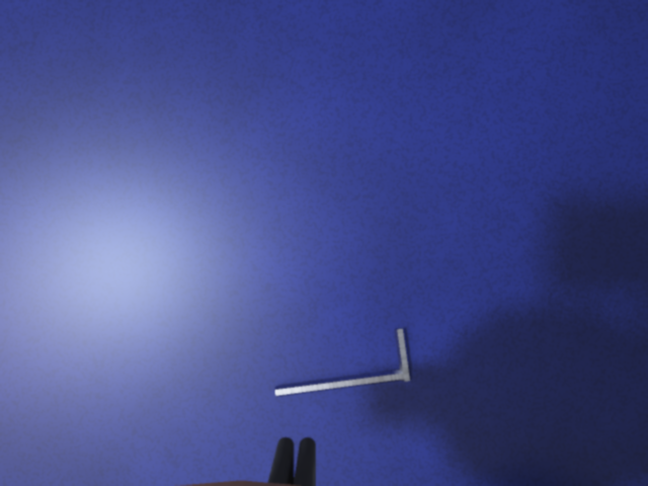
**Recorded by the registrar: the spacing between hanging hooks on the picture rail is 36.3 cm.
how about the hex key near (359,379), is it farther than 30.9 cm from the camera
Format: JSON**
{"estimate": false}

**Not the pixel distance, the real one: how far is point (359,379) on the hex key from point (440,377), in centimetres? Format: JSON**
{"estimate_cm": 3.5}

